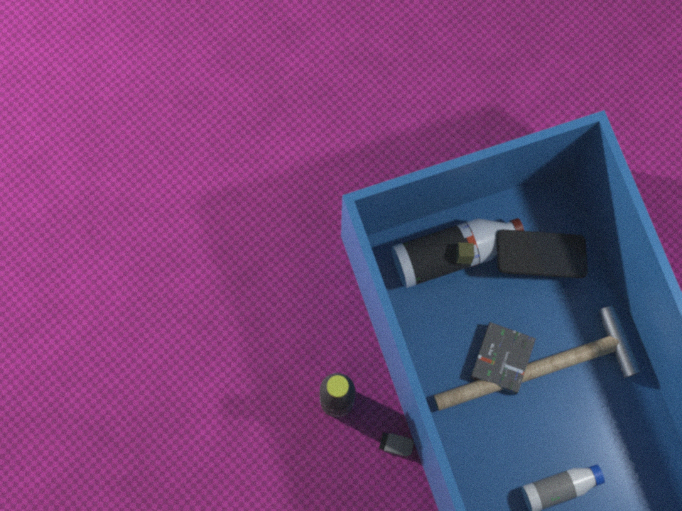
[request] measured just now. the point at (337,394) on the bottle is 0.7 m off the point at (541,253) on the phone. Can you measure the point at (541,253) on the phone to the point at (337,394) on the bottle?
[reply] 0.7 m
